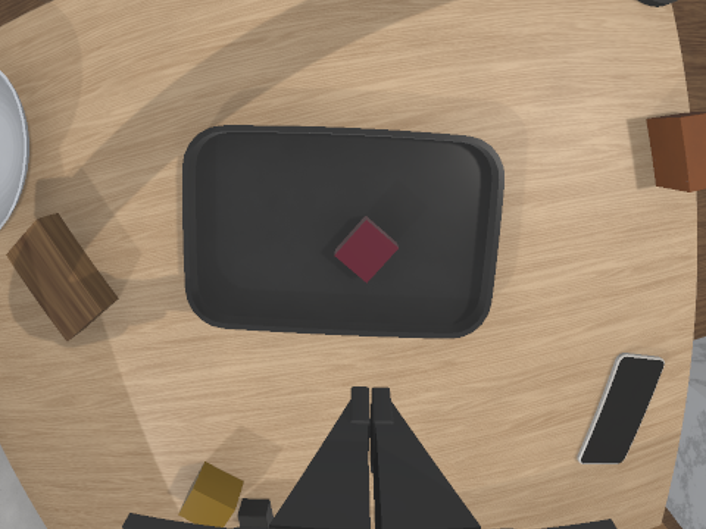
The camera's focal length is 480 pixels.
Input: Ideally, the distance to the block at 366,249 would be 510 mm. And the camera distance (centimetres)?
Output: 40.1cm
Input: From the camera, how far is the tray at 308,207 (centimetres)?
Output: 41.8cm
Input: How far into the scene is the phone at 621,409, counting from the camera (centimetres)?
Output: 46.5cm
